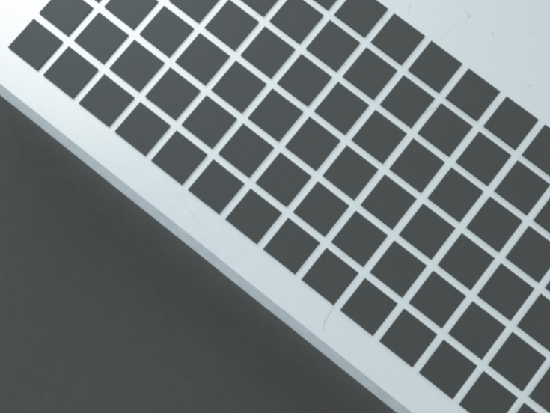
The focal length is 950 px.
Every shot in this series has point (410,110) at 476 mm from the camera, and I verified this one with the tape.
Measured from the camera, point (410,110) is 476 mm away.
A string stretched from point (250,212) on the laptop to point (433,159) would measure 95 mm.
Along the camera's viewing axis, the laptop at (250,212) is 462 mm out.
